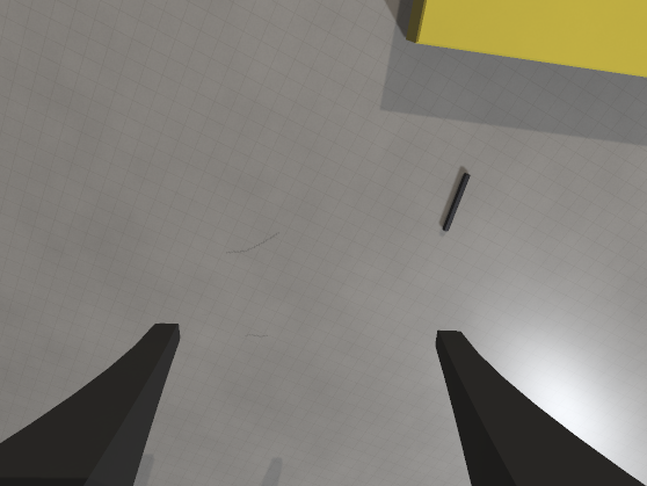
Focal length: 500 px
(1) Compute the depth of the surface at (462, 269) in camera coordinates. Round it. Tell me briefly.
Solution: 27 centimetres.
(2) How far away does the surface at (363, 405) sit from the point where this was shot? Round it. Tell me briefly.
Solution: Around 30 centimetres.
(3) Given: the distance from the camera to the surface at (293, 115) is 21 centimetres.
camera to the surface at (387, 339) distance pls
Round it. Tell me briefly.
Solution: Depth: 26 centimetres.
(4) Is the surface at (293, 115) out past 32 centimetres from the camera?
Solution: no
